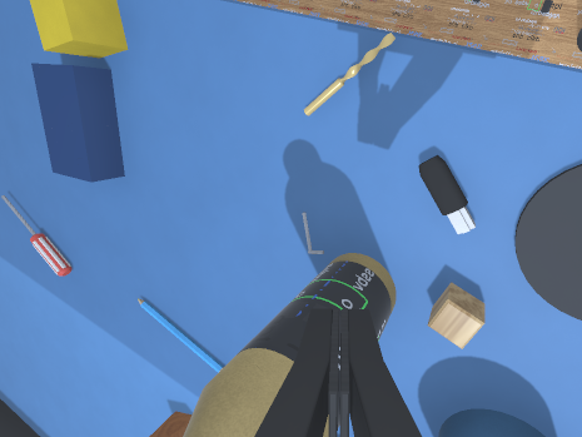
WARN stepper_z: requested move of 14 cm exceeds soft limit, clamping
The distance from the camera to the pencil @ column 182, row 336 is 39.2 cm.
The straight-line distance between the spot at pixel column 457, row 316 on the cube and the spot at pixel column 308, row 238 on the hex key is 12.3 cm.
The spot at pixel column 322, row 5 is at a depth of 100.1 cm.
